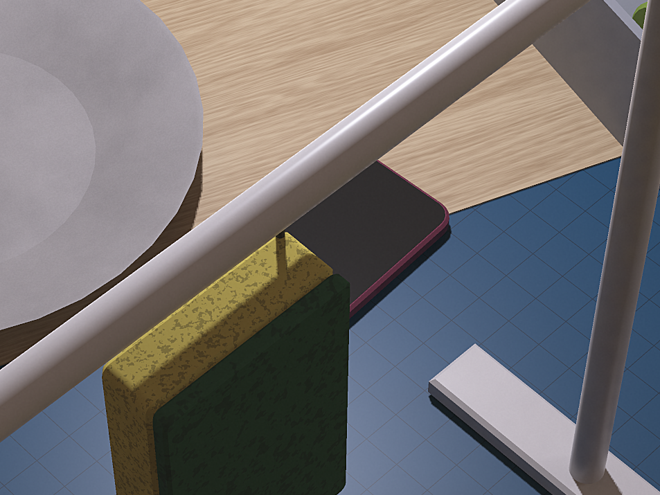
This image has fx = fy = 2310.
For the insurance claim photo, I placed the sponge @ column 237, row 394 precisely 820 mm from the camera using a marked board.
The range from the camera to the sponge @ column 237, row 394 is 820 mm.
